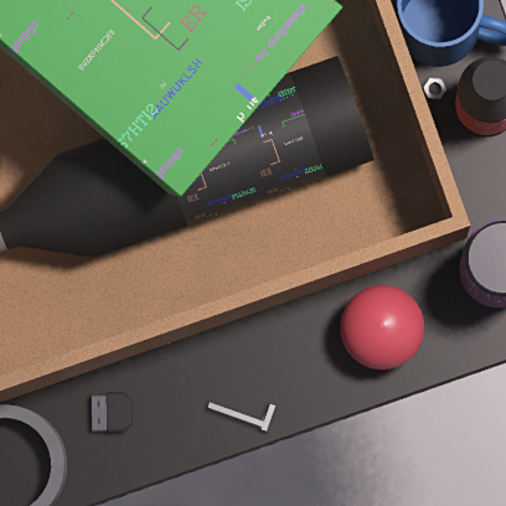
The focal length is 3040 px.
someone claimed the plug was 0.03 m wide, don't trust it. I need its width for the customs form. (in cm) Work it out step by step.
Depth ≈ 241.7 cm
Edge pixels: (92, 412), (132, 412)
Size in the image = 132 - 92 = 40 px
Physical size = depth × size in the image / focal length = 241.7 × 40 / 3040 = 3.2 cm
